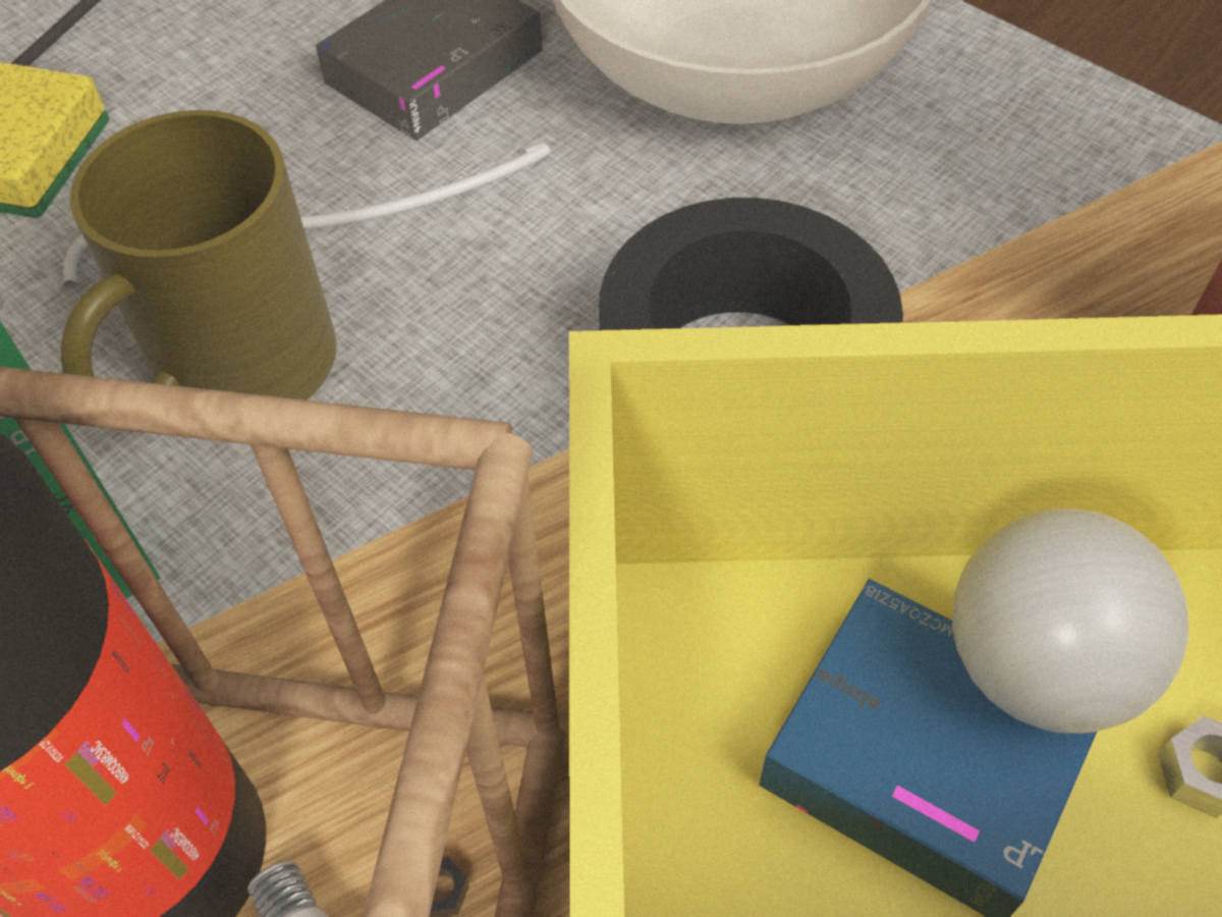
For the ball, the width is 6.4 centimetres.
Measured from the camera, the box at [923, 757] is 39 centimetres away.
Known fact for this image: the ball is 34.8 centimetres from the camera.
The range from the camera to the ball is 34.8 centimetres.
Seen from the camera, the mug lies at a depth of 44.3 centimetres.
